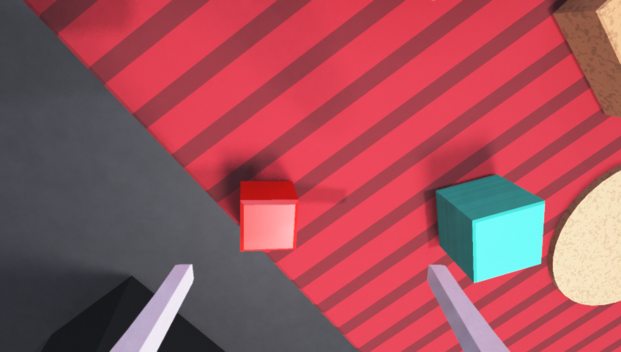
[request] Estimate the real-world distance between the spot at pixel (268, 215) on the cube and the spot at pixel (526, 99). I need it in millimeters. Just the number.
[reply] 135
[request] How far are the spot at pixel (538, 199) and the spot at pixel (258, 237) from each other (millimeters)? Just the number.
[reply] 122
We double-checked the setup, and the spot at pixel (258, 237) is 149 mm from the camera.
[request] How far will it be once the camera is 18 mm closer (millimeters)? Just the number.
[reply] 131
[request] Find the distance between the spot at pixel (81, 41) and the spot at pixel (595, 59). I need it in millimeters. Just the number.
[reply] 213
